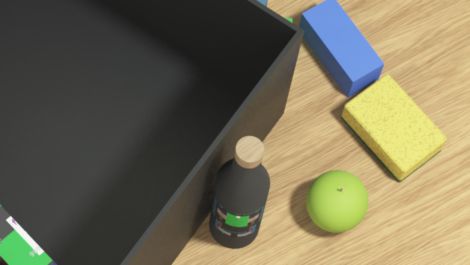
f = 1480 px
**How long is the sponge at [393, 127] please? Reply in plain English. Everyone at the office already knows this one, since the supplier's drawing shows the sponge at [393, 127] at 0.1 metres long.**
The span of the sponge at [393, 127] along its longest direction is 0.1 metres.

